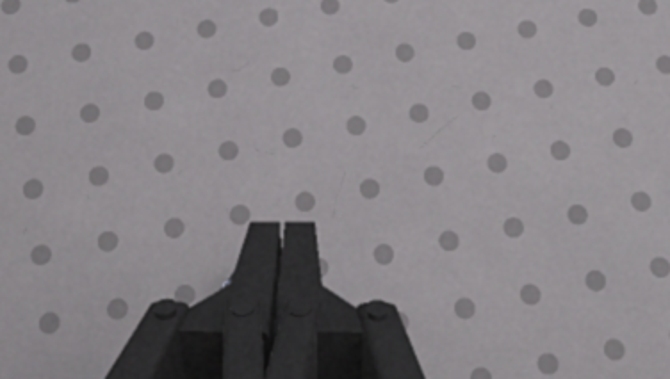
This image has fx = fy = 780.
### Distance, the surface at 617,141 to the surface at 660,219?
~34 mm

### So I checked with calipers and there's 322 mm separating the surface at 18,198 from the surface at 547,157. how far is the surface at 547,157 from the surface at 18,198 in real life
322 mm

